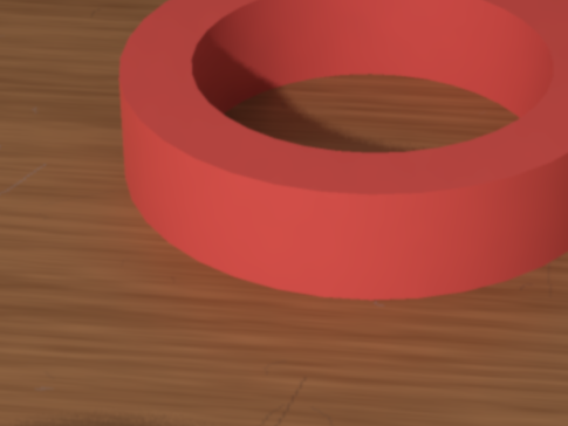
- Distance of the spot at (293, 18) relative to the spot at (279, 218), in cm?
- approximately 8.4 centimetres
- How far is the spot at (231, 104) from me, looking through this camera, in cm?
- approximately 43.7 centimetres
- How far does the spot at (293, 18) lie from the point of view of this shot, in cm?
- approximately 43.8 centimetres
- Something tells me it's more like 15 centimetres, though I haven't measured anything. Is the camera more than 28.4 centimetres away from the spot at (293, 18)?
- yep
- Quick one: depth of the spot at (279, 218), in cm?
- approximately 36.8 centimetres
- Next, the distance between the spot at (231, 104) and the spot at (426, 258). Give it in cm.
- approximately 8.5 centimetres
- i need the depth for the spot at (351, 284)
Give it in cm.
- approximately 37.2 centimetres
